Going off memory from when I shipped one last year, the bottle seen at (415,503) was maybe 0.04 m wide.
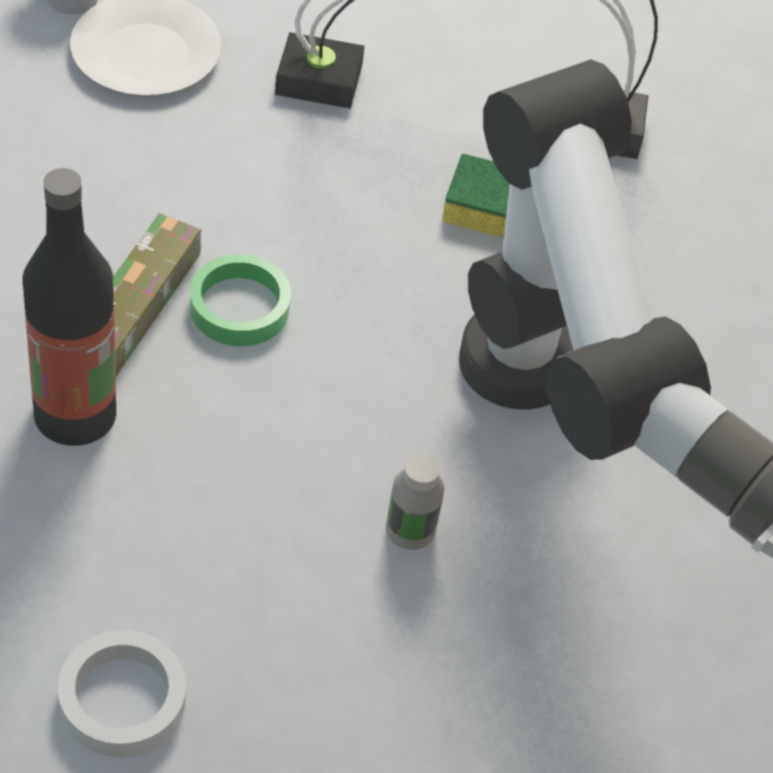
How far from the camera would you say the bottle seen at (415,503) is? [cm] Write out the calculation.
True size ≈ 4.4 cm
Opposite edges: (391, 496), (441, 506)
Size in pixels = sqrt((441 - 391)^2 + (506 - 496)^2) = 51 px
Focal length ≈ 1850 px
Depth = focal length * true size / size in pixels = 1850 * 4.4 / 51 = 159.6 cm
